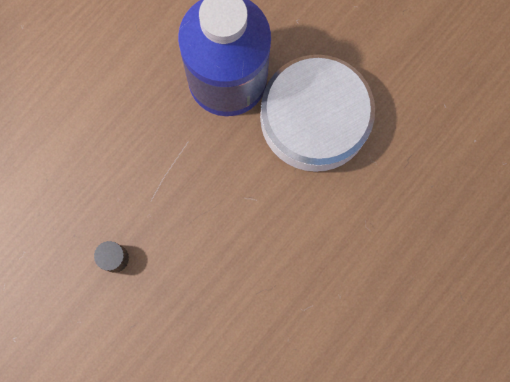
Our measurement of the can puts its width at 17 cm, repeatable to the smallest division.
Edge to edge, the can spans 17 cm.
